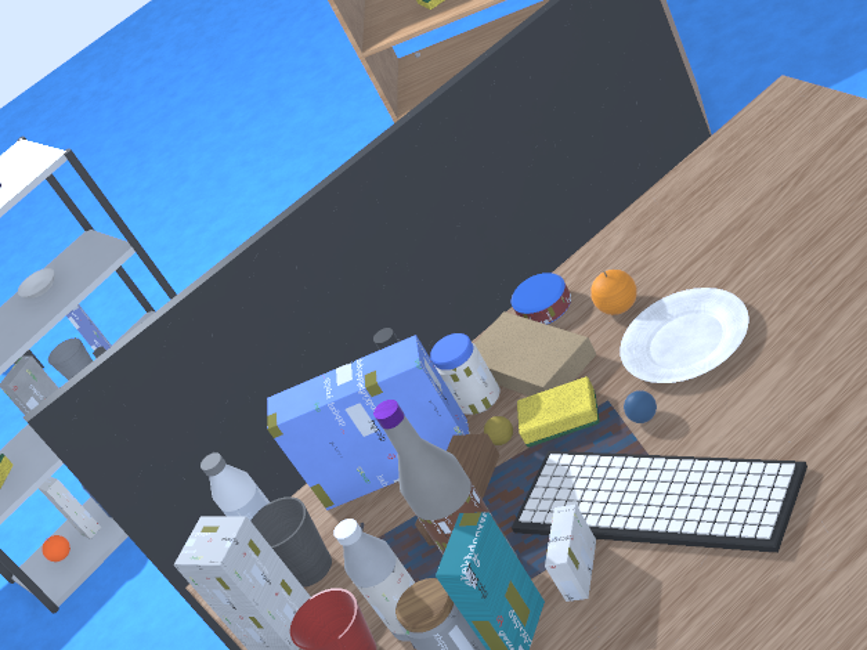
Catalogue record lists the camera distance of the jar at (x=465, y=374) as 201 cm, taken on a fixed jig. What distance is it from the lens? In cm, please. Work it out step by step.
Distance from the camera ≈ 201.0 cm, as given
So the depth is 201.0 cm.
